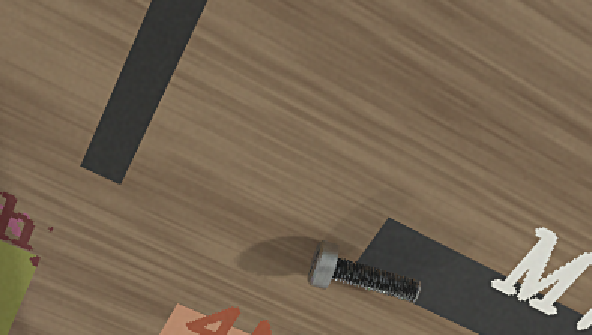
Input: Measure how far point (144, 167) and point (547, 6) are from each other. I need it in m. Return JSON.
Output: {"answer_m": 0.127}
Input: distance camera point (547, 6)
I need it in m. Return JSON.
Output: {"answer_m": 0.195}
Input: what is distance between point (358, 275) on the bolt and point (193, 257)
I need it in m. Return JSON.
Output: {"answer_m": 0.056}
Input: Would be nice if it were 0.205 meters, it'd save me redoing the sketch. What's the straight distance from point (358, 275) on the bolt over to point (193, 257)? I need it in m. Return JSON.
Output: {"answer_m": 0.056}
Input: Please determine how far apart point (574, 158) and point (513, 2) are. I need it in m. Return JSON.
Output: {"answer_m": 0.053}
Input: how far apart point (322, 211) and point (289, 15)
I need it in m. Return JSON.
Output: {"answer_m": 0.063}
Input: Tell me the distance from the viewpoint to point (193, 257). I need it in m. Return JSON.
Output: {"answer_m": 0.245}
